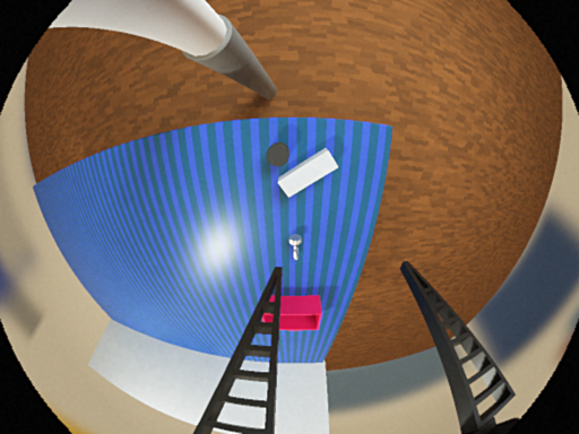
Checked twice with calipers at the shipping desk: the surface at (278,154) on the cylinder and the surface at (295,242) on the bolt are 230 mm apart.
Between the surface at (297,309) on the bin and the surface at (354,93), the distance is 1482 mm.
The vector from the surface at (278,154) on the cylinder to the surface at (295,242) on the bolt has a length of 230 mm.
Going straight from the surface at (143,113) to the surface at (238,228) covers 1750 mm.
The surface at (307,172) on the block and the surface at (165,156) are 365 mm apart.
